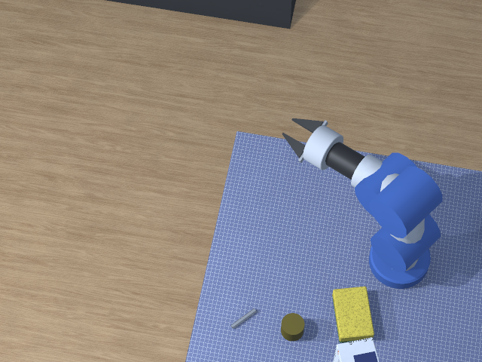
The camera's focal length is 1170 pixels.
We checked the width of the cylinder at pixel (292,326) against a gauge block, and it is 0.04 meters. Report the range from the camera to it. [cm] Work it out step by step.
Real span = 4.0 cm (as stated)
Opposite edges: (281, 327), (303, 327)
Apparent span = 303 - 281 = 22 px
Depth = focal length × real span / apparent span = 1170 × 4.0 / 22 = 212.7 cm
